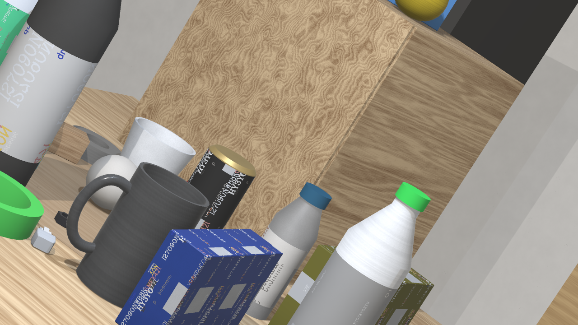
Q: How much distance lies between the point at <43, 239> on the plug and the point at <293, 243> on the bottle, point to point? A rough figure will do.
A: 1 foot
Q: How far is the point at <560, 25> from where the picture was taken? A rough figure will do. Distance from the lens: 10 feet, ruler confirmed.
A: 10 feet
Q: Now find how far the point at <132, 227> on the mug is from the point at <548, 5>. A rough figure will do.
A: 6 feet
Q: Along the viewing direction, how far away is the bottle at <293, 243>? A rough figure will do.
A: 5 feet
